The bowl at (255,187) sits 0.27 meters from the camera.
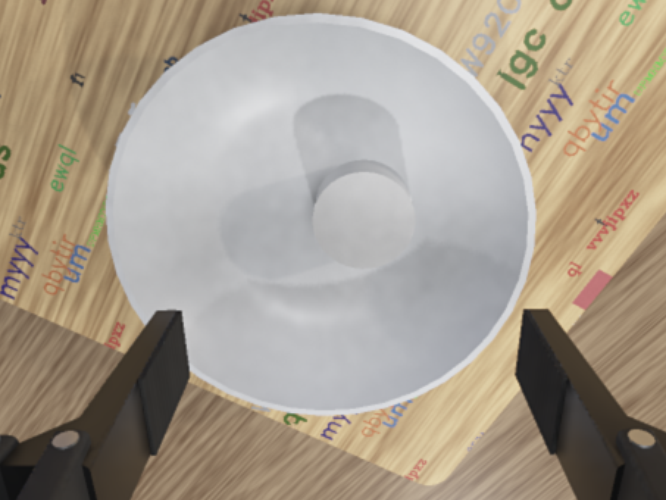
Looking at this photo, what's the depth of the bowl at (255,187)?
0.27 meters.
